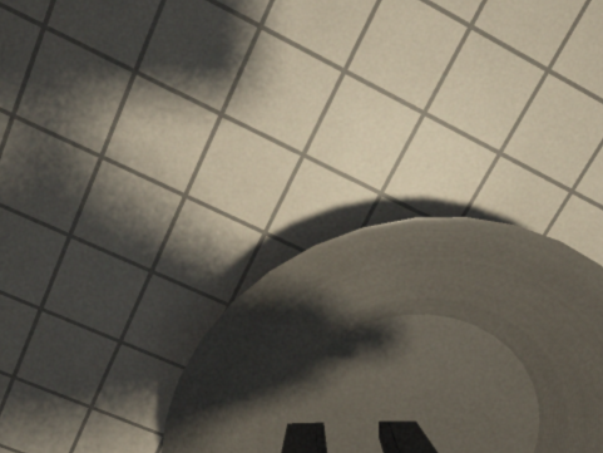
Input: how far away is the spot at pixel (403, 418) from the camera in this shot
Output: 14.2 cm
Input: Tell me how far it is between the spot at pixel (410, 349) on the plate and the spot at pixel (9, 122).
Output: 13 cm
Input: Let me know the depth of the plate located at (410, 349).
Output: 13.7 cm
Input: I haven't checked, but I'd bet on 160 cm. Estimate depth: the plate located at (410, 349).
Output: 13.7 cm
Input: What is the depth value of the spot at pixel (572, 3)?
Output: 12 cm
